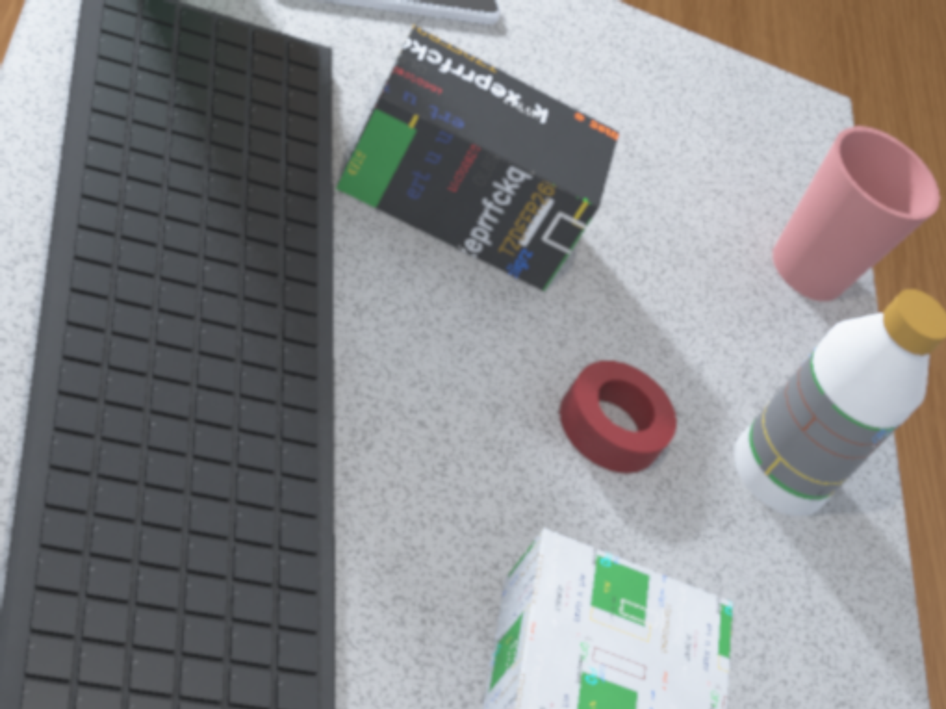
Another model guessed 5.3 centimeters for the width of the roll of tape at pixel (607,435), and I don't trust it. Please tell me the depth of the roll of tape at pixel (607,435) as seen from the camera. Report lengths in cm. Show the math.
Real size ≈ 5.4 cm
Edge pixels: (572, 383), (661, 450)
Size in the image = √((661 − 572)² + (450 − 383)²) = 111 px
Focal length ≈ 1740 px
Distance = focal length × real size / size in the image = 1740 × 5.4 / 111 = 84.6 cm
